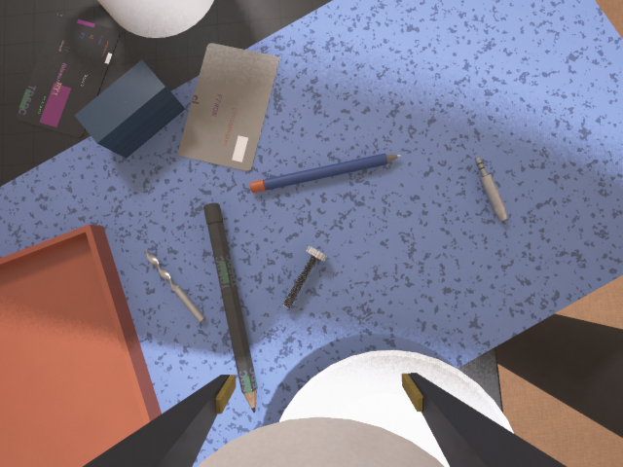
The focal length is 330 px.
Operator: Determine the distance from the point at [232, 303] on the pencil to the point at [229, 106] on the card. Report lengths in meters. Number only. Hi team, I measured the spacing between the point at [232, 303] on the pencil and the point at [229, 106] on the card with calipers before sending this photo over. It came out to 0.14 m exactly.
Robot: 0.14
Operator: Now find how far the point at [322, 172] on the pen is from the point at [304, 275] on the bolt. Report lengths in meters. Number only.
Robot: 0.071
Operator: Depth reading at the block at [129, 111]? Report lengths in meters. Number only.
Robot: 0.21
